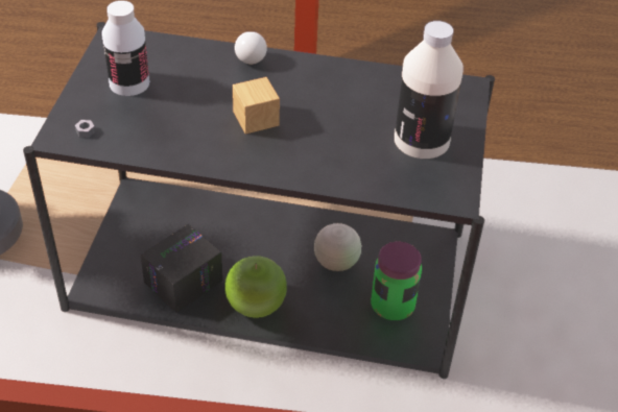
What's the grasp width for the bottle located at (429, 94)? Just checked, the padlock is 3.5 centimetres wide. 6.4 centimetres
